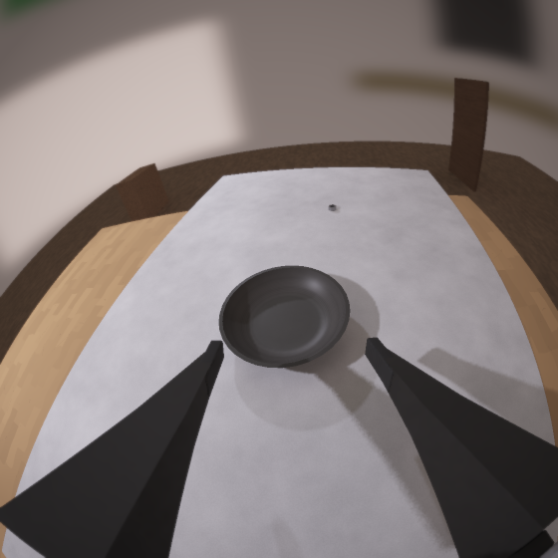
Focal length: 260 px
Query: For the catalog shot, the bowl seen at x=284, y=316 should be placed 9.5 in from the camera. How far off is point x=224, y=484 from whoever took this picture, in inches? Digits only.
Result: 4.5
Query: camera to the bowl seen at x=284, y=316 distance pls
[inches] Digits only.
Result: 7.9
